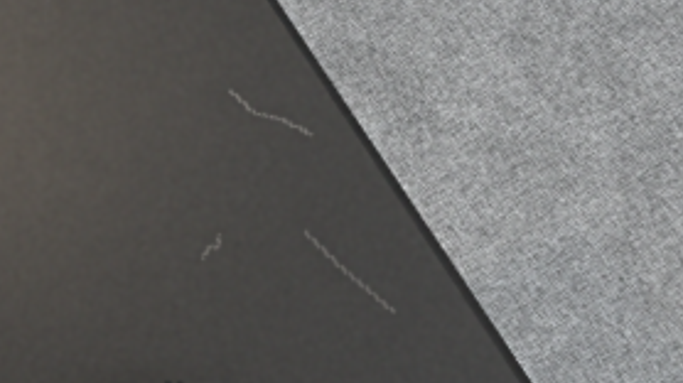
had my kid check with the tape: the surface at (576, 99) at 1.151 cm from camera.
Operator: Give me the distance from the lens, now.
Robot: 1.151 cm can't be right. It looks like about 1.151 metres.
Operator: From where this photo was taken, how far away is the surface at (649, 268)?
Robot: About 1.098 metres
